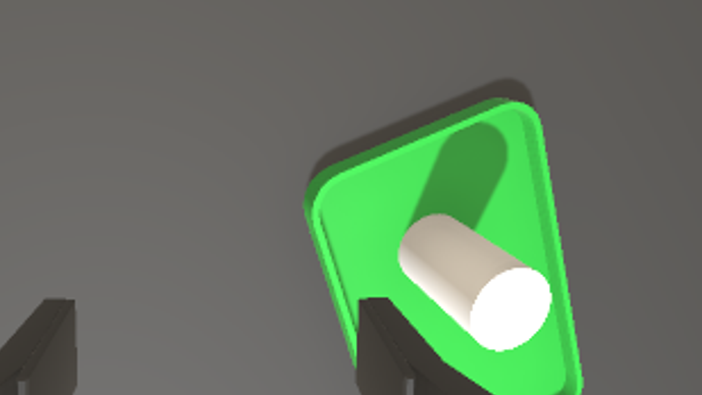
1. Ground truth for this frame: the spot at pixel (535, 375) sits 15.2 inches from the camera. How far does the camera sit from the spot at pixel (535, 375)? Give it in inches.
15.2 inches.
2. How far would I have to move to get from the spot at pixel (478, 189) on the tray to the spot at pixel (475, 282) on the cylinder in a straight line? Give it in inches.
Roughly 2.8 inches.
